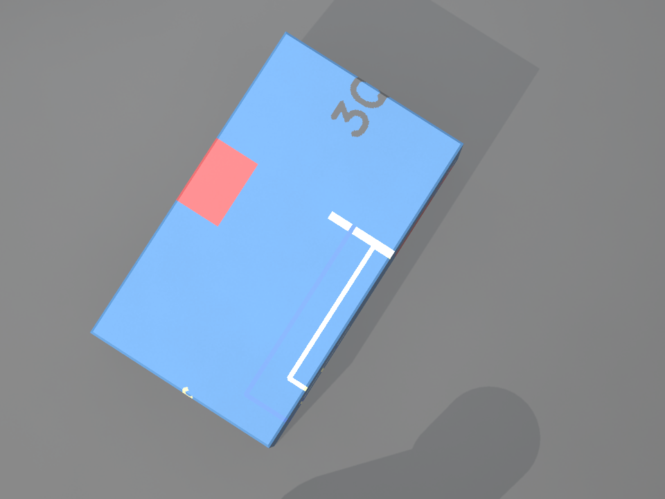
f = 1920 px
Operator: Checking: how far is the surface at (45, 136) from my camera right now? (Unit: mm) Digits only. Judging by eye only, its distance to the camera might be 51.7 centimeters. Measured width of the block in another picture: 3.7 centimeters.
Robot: 691
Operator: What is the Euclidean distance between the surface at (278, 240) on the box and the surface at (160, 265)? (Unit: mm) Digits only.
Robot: 40
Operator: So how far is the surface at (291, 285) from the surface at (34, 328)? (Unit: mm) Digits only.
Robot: 103
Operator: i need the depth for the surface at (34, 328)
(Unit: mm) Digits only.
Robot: 685
